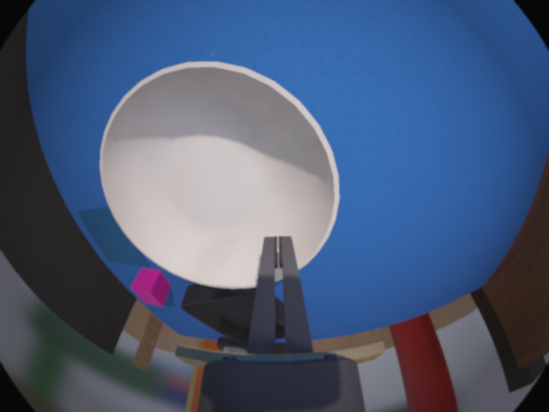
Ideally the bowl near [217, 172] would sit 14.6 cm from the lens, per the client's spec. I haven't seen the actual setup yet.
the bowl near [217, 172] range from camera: 14.8 cm
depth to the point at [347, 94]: 11.6 cm
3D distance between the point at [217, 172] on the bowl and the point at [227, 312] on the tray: 23.6 cm
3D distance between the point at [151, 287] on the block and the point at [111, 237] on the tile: 8.8 cm
